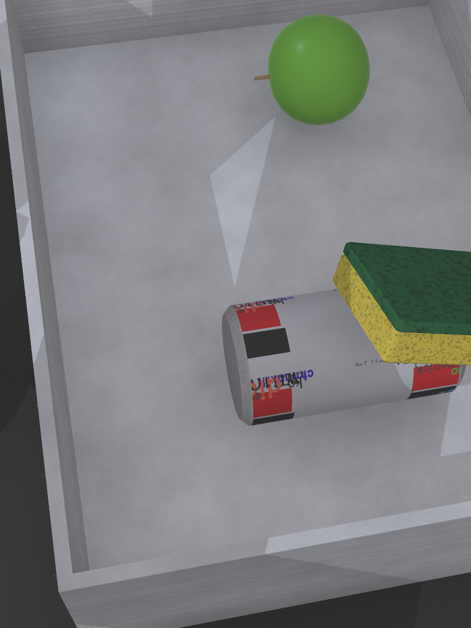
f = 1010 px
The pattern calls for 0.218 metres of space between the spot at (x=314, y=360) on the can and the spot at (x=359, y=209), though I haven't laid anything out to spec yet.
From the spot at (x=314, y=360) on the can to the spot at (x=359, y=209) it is 0.154 metres.
